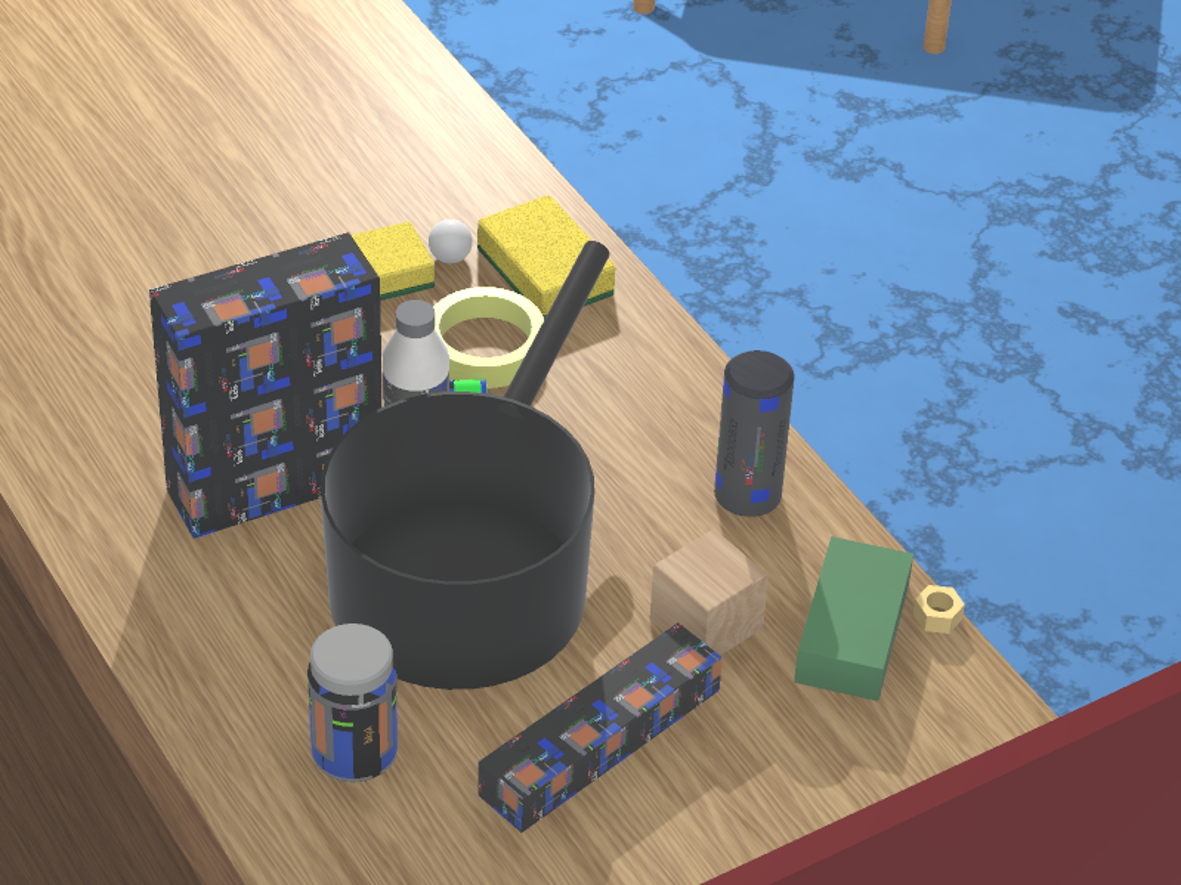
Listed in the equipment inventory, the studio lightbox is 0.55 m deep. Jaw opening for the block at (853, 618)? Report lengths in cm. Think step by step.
Distance ≈ 220.3 cm
Edge pixels: (811, 606), (896, 629)
Size in the image = √((896 - 811)² + (629 - 606)²) = 88 px
Focal length ≈ 2990 px
Actual size = distance · size in the image / focal length = 220.3 · 88 / 2990 = 6.5 cm
